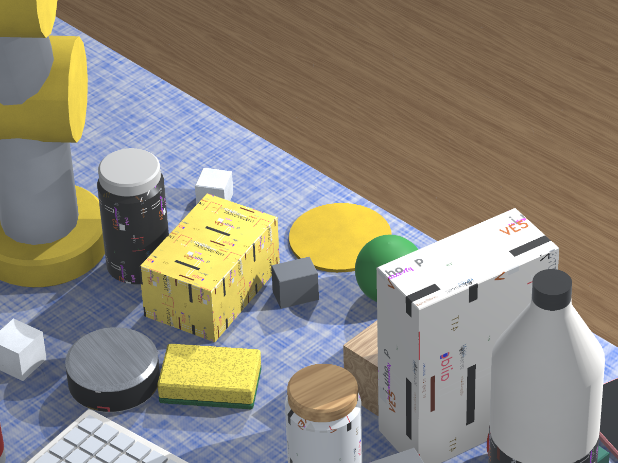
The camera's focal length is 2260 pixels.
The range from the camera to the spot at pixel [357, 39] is 358 cm.
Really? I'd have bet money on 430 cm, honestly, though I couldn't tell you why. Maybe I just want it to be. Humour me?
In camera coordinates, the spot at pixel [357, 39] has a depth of 358 cm.
